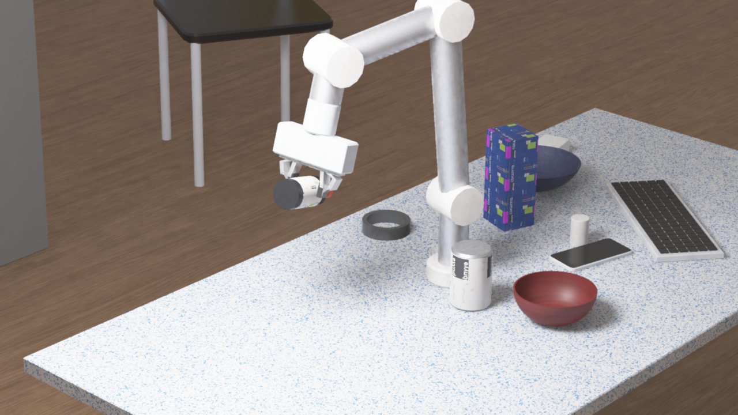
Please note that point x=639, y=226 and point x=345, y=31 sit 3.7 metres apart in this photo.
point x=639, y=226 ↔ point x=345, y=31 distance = 3.7 metres
